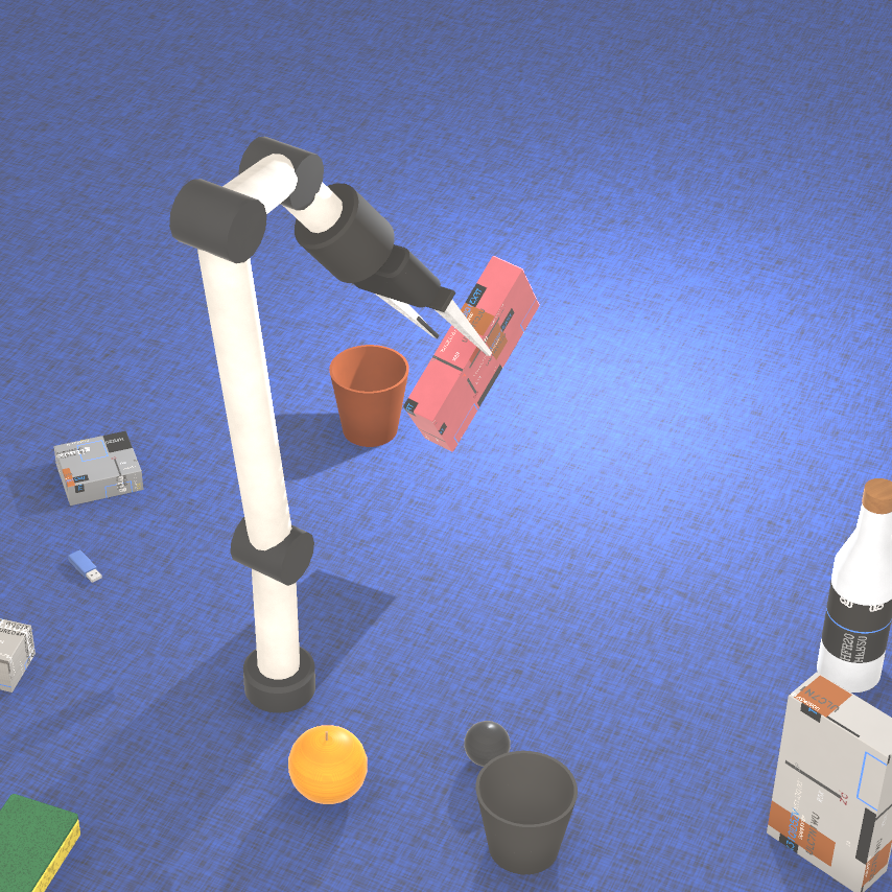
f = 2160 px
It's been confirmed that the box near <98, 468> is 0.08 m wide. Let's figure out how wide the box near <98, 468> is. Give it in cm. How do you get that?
Actual size = 8.0 cm (given)
No estimate is needed, so the answer is 8.0 cm.
